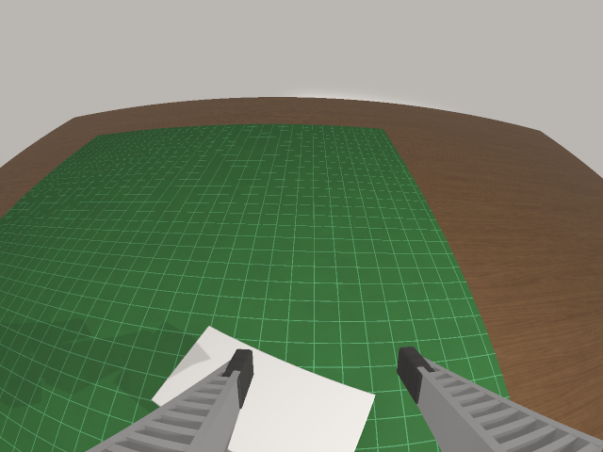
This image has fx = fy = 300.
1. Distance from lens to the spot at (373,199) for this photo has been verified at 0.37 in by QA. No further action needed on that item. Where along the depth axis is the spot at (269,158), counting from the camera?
about 24.9 in
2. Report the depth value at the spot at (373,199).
0.37 in can't be right. It looks like about 20.1 in.
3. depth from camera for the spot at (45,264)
about 14 in
